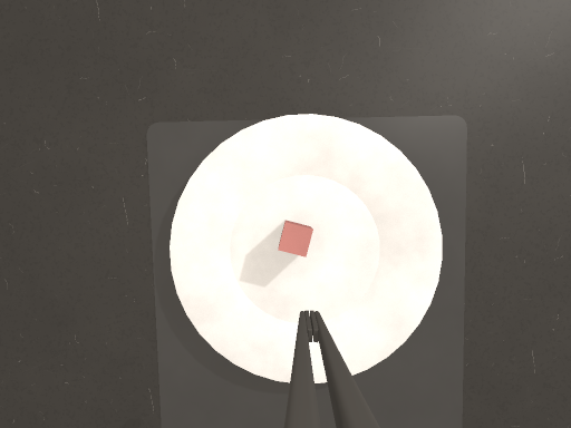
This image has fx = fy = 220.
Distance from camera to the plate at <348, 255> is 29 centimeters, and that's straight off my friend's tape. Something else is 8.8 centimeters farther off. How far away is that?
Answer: 37.8 centimeters
